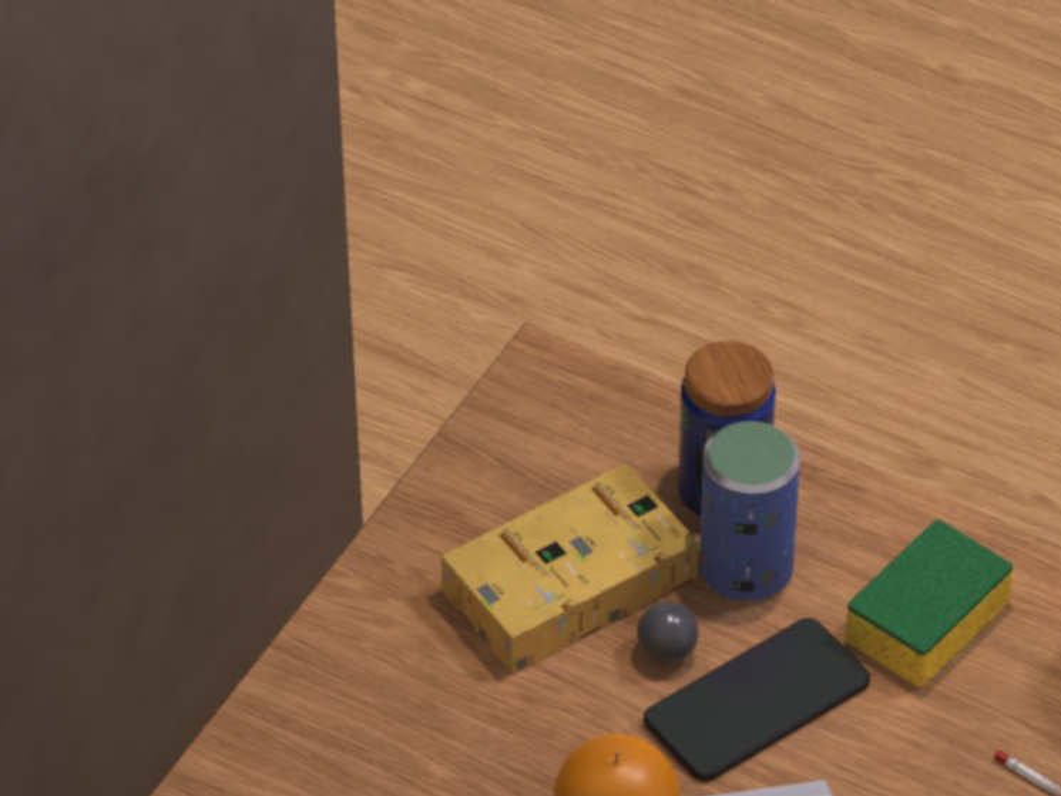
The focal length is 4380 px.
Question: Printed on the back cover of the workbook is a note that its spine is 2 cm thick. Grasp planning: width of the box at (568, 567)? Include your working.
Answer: Depth ~ 303.4 cm
Edges: (539, 508), (601, 626)
Apparent size = sqrt((601 - 539)**2 + (626 - 508)**2) = 133 px
Real size = depth * apparent size / focal length = 303.4 * 133 / 4380 = 9.2 cm
